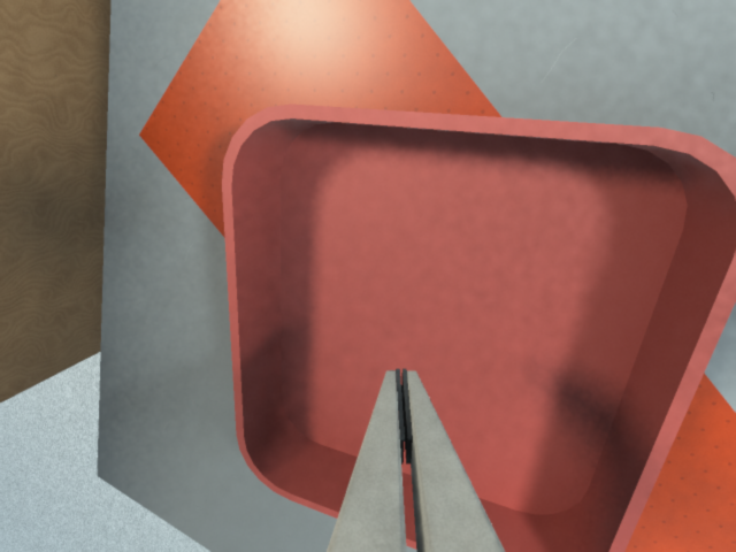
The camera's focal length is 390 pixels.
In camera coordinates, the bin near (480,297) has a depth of 26 cm.
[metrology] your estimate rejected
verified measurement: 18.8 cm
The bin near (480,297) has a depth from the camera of 18.8 cm.
